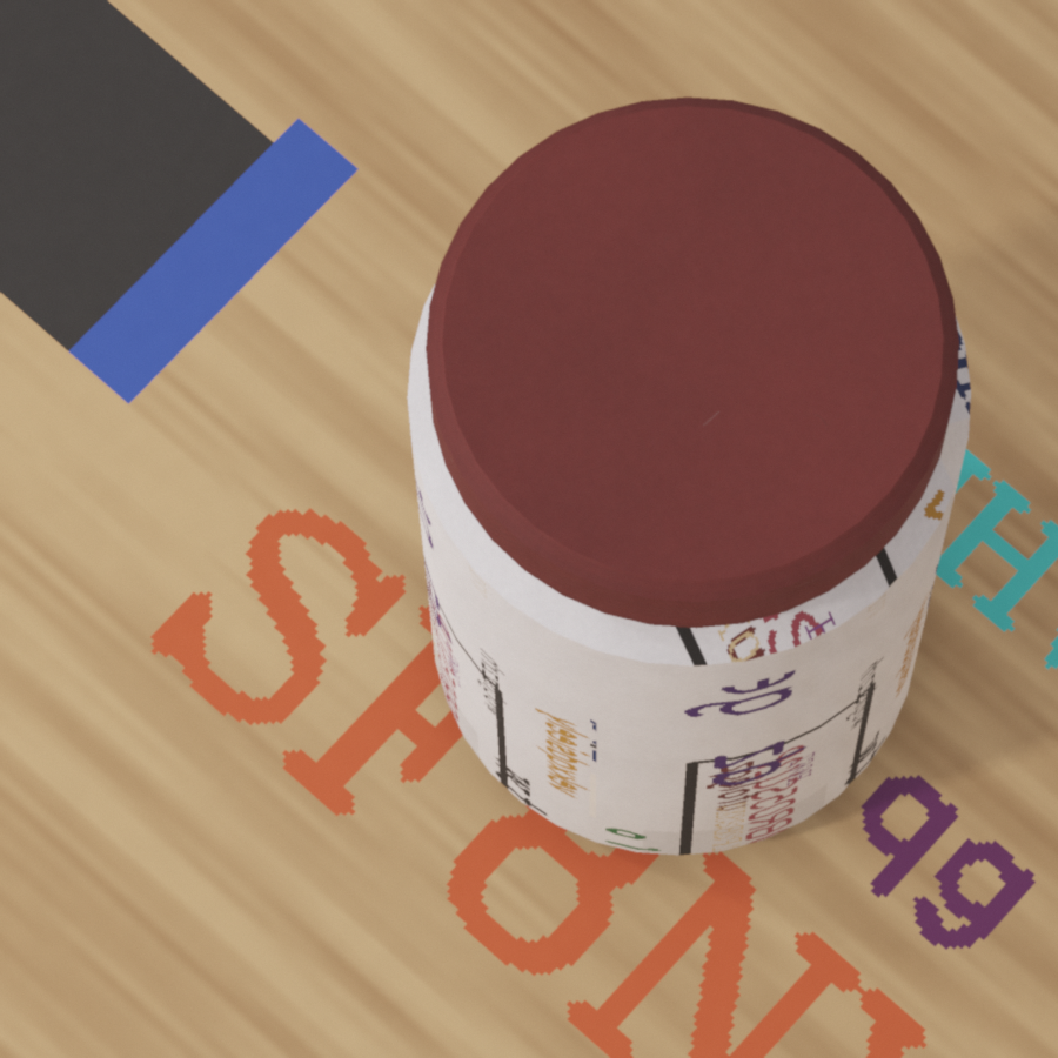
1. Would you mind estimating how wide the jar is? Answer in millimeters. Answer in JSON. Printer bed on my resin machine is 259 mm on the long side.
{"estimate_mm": 66}
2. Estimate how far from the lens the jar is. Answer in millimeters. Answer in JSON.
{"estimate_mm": 581}
